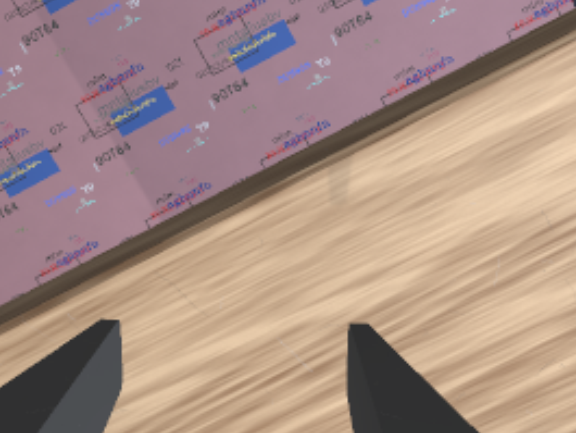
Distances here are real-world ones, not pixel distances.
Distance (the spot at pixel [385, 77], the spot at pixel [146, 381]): 90.2 cm
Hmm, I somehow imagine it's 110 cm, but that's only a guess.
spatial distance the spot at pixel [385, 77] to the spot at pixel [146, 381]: 90.2 cm
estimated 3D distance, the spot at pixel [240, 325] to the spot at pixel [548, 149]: 9.7 cm
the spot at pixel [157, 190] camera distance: 103.8 cm
